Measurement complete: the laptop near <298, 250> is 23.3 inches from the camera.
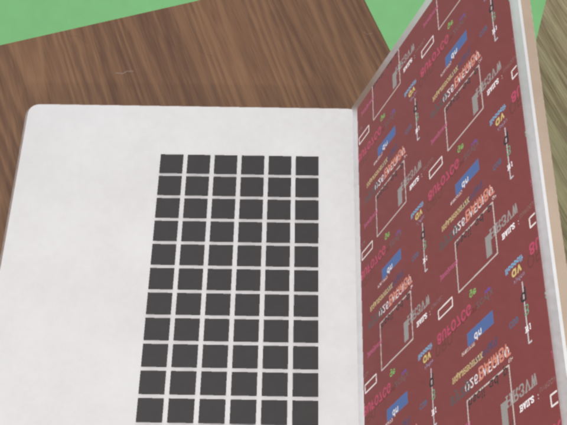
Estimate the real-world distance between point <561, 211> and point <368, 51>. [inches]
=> Approximately 10.4 inches.
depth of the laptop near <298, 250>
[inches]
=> 23.3 inches.
